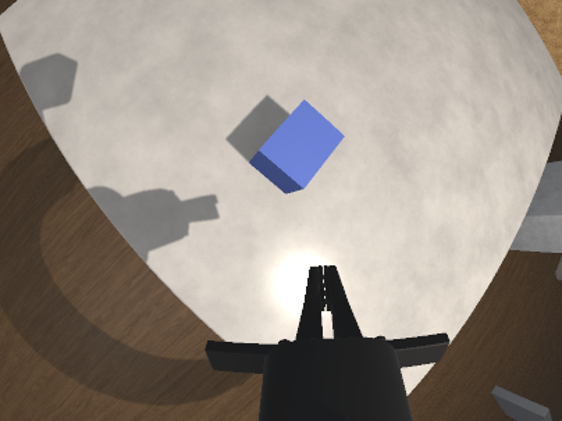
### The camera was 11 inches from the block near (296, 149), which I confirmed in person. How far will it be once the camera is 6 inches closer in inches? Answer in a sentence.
That would be 5 inches.

